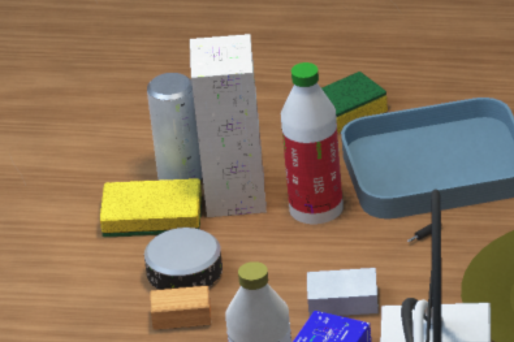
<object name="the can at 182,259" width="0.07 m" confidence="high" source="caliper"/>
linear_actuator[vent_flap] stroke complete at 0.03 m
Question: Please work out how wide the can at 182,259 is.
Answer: 0.07 m

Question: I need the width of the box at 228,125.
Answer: about 0.06 m

